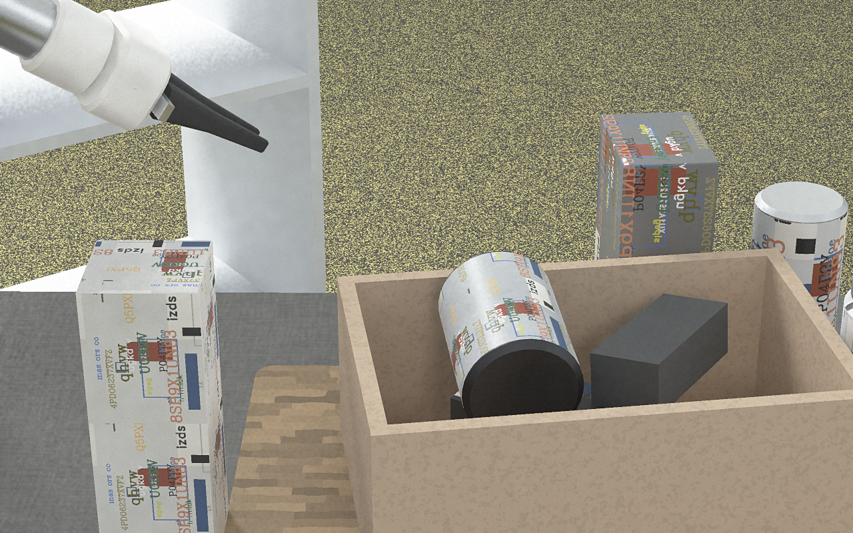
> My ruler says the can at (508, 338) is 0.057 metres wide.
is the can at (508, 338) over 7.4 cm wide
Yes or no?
No.
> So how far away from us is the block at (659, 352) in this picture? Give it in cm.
89.5 cm.
